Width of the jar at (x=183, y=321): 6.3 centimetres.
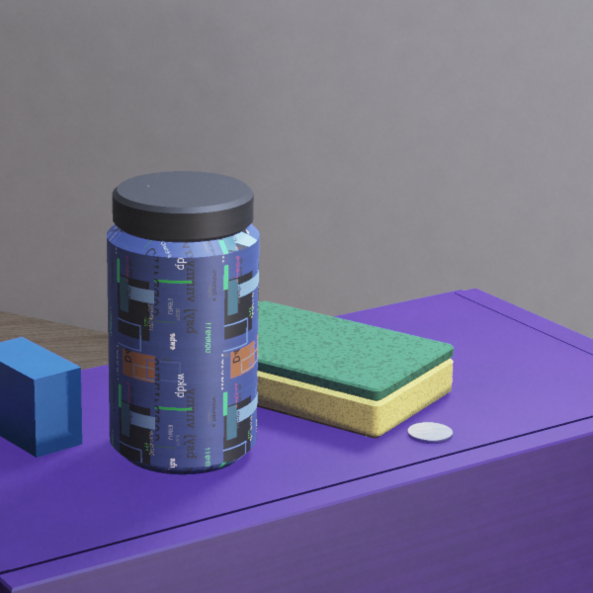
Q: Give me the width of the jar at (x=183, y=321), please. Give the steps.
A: Actual span ≈ 6.3 cm, as given
So the width is 6.3 cm.
